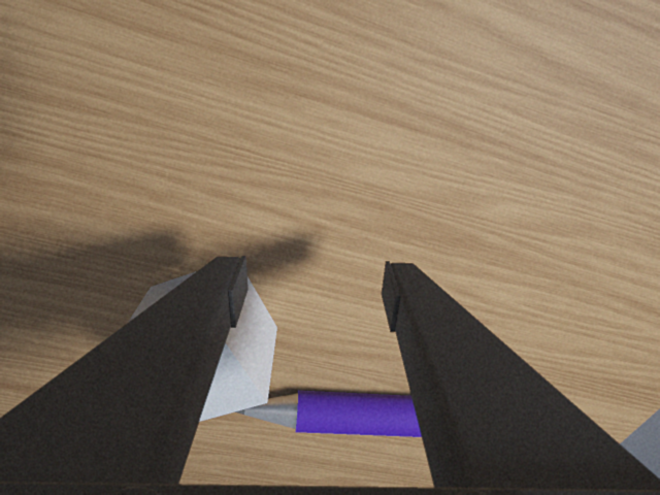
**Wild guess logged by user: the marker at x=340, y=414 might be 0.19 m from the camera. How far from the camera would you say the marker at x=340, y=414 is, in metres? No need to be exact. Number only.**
0.16

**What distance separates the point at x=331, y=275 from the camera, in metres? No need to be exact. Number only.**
0.14

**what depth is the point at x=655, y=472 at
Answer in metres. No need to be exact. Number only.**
1.56

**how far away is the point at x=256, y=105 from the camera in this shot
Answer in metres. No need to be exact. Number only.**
0.11

